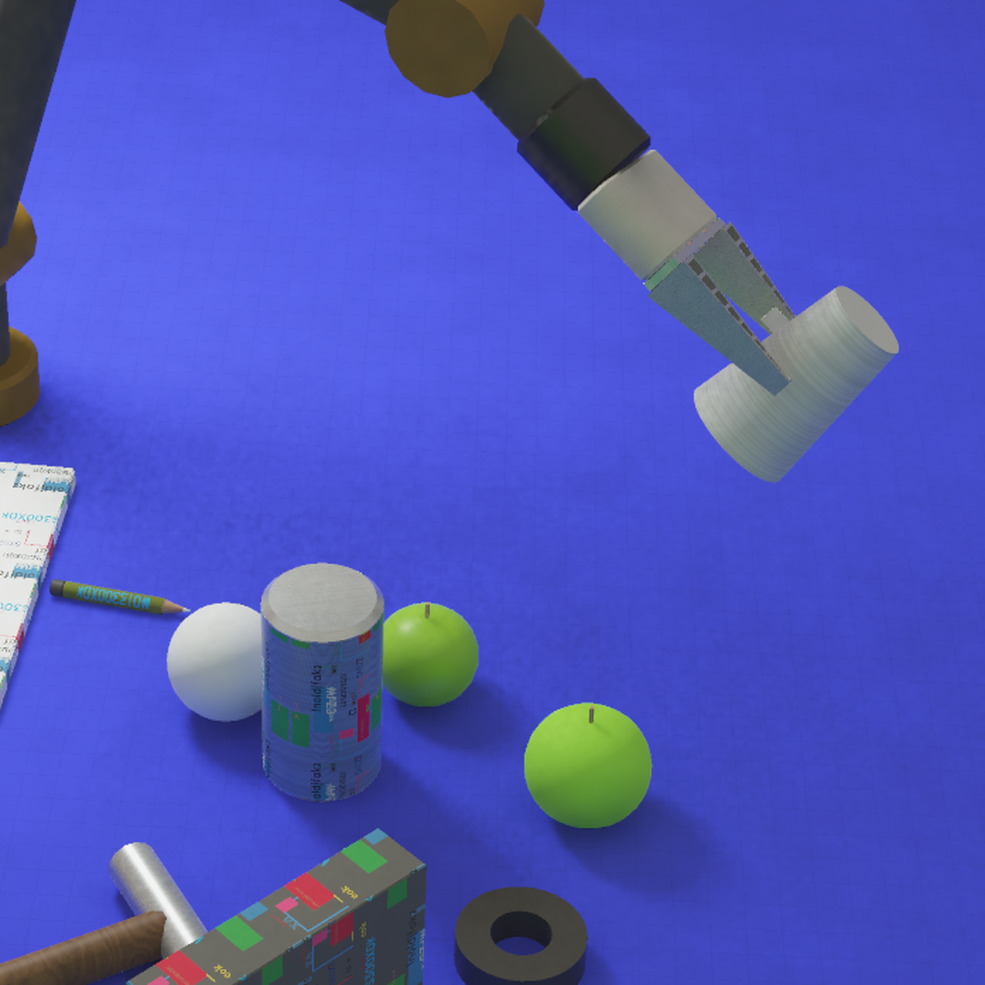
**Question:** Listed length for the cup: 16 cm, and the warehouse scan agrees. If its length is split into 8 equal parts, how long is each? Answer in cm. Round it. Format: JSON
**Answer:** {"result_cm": 2}

